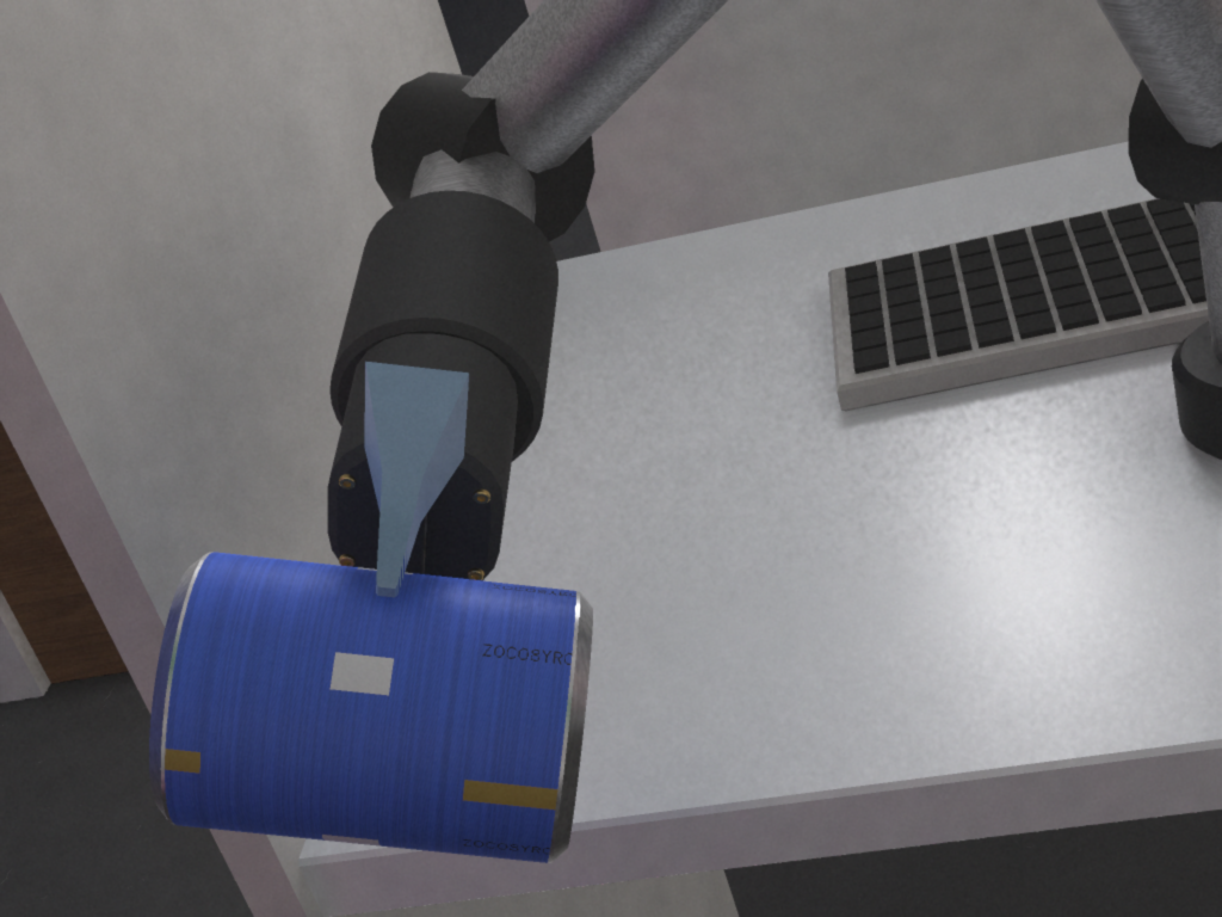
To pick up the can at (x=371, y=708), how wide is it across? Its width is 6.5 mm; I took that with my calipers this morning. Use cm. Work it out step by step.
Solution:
6.5 mm can't be right, so I'll go by the picture.
Depth ≈ 46.6 cm
Edges: (354, 842), (380, 596)
Apparent span = √((380 − 354)² + (842 − 596)²) = 247 px
Focal length ≈ 1780 px
Real span = depth × apparent span ÷ focal length = 46.6 × 247 ÷ 1780 = 6.5 cm
